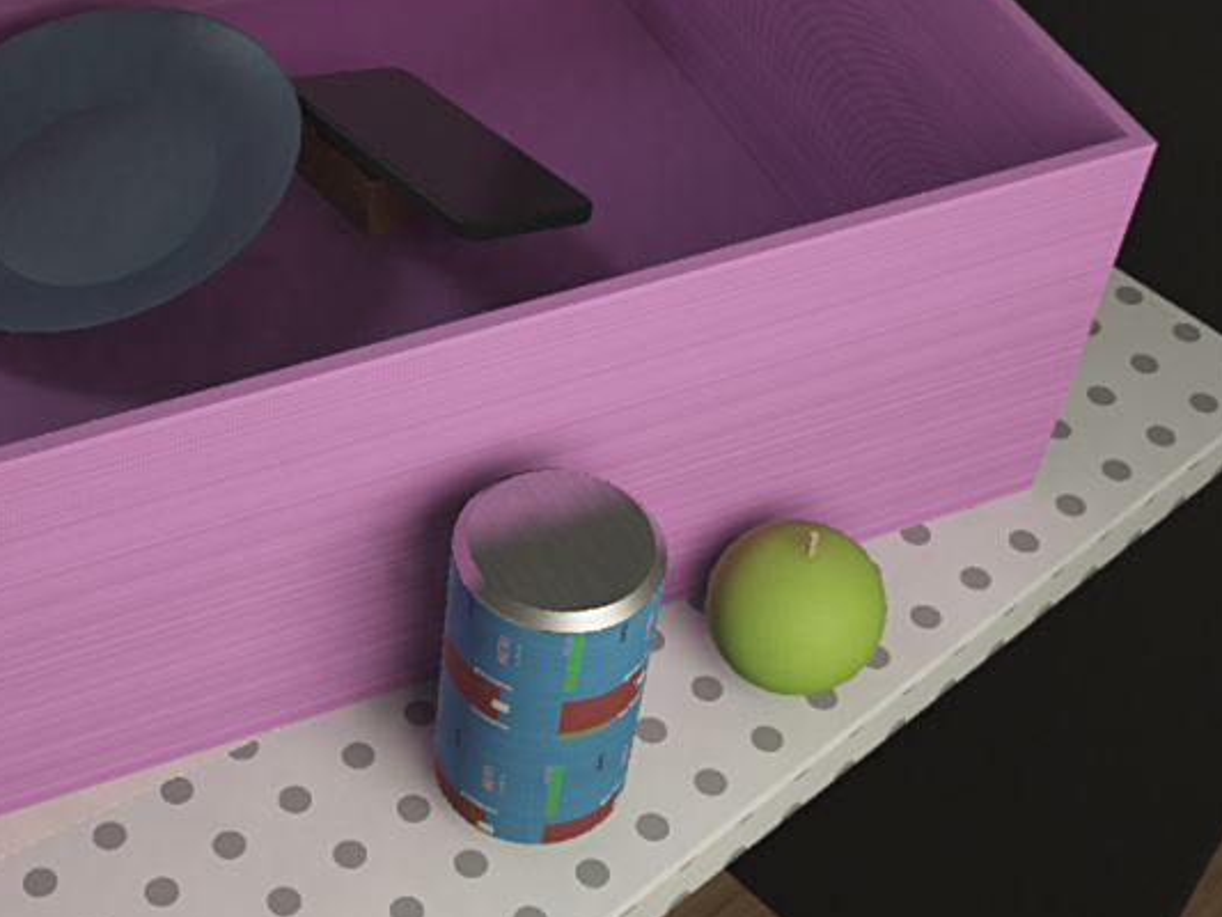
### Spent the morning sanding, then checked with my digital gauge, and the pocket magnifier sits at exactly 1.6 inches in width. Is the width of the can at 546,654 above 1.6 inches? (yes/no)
Yes

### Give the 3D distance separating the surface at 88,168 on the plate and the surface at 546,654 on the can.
I get 14.8 inches.

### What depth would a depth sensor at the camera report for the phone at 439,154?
The phone at 439,154 sits about 37.1 inches away.

